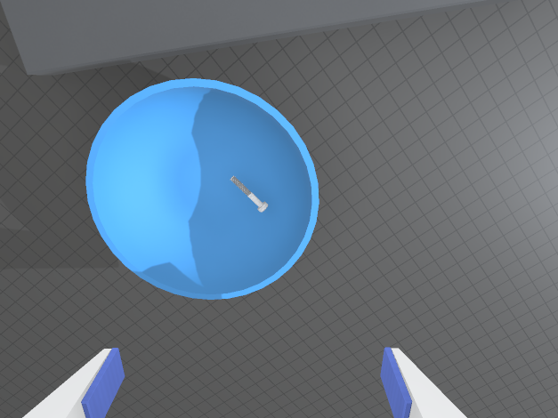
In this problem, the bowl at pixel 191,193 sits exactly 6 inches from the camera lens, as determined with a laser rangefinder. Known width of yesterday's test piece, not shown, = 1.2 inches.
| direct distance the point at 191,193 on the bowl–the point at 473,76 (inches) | 5 |
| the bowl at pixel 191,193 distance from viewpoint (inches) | 6 |
